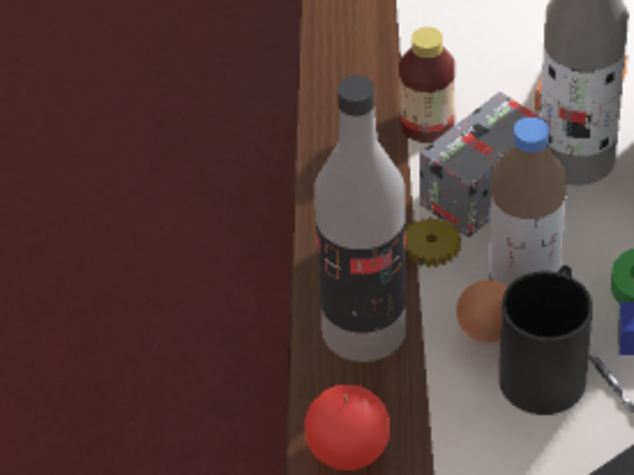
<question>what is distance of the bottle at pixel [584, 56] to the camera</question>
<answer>~1.91 m.</answer>
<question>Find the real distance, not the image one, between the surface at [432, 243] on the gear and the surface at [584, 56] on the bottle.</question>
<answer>~0.23 m.</answer>
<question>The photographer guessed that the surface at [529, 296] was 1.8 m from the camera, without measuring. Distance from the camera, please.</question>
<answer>~1.84 m.</answer>
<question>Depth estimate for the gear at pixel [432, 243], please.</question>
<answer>~1.97 m.</answer>
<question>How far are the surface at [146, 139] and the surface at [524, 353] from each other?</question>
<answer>~1.26 m.</answer>
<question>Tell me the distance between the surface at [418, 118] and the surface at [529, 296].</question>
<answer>~0.28 m.</answer>
